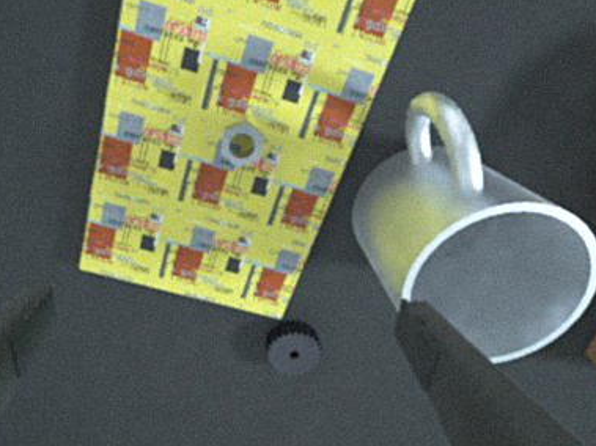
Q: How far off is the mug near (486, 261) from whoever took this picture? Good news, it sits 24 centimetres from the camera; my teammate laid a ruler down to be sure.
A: 24 centimetres
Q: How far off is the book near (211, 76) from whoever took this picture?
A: 19.7 centimetres
